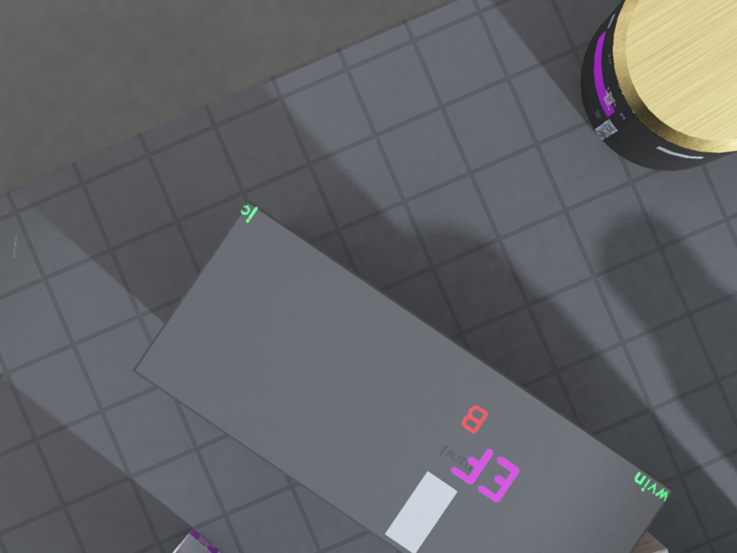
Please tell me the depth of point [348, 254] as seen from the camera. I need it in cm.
76.4cm.
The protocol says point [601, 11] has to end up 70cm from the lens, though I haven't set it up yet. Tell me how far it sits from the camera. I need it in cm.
76.5cm.
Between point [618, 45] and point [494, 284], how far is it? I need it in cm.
14.2cm.
